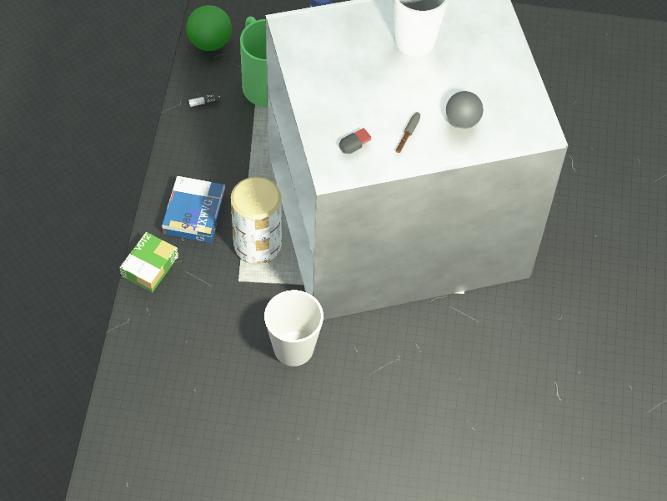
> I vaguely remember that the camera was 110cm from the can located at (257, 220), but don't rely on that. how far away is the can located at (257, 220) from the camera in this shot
189cm.
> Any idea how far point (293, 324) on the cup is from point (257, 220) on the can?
15cm.
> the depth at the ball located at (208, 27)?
212cm.
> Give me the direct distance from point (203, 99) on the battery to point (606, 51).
61cm.
